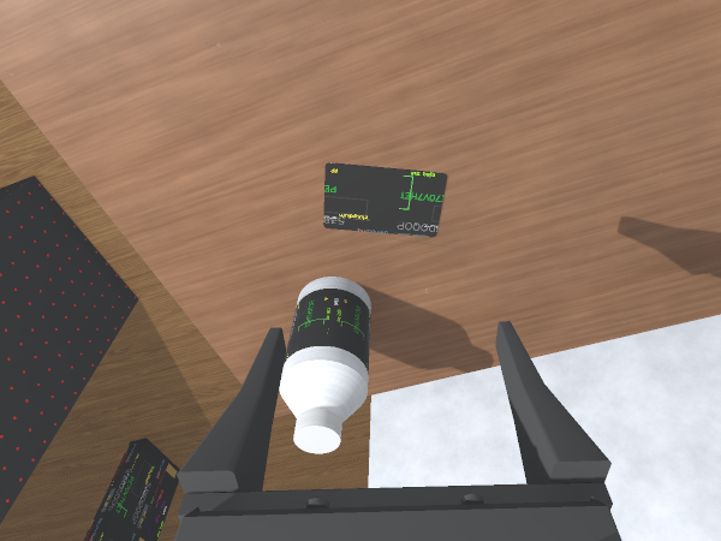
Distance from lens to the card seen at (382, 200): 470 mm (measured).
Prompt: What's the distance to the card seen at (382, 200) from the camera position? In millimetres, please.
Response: 470 mm

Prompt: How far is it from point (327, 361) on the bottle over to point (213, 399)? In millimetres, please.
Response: 2319 mm

